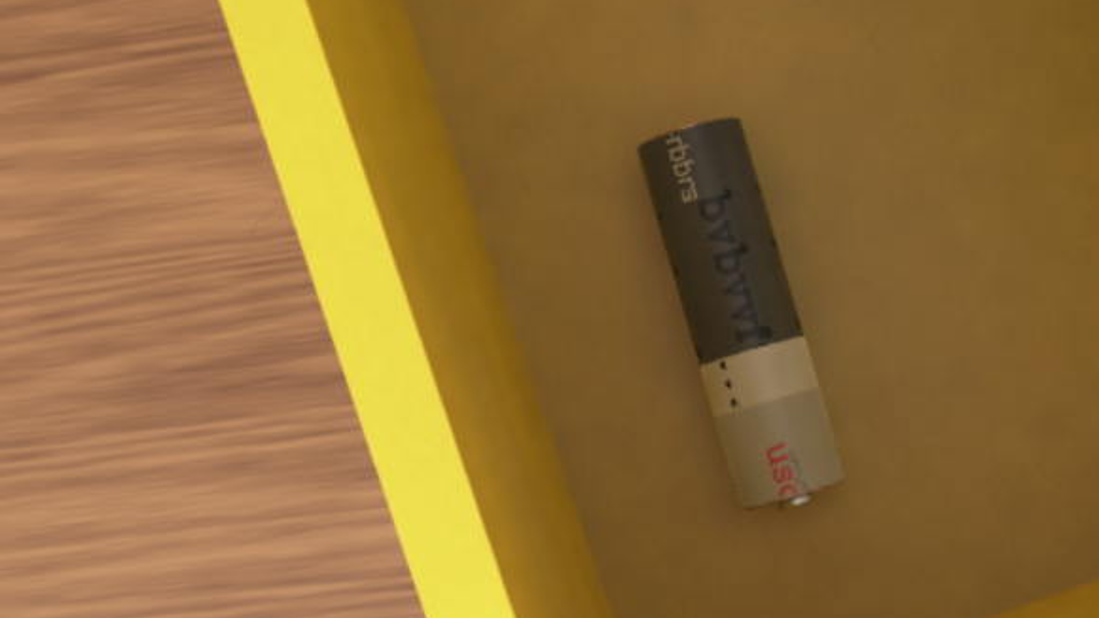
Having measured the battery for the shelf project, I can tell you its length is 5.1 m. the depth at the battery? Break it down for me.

5.1 m can't be right, so I'll go by the picture.
Physical size ≈ 5.1 cm
Opposite edges: (686, 128), (797, 505)
Size in the image = √((797 - 686)² + (505 - 128)²) = 393 px
Focal length ≈ 3330 px
Distance = focal length × physical size / size in the image = 3330 × 5.1 / 393 = 43.2 cm
